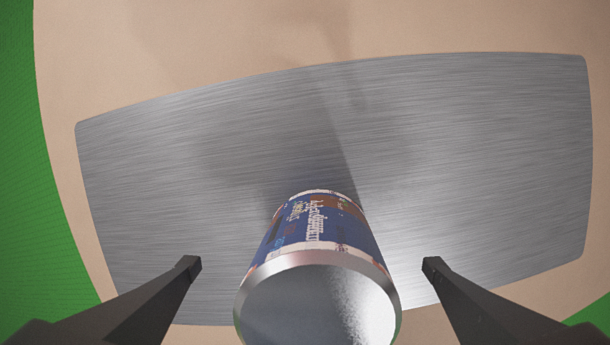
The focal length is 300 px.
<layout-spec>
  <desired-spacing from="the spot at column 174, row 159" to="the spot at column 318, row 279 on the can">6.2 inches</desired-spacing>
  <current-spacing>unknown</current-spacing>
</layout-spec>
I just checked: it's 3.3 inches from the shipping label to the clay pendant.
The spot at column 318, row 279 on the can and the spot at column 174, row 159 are 6.3 inches apart.
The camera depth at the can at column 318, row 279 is 4.3 inches.
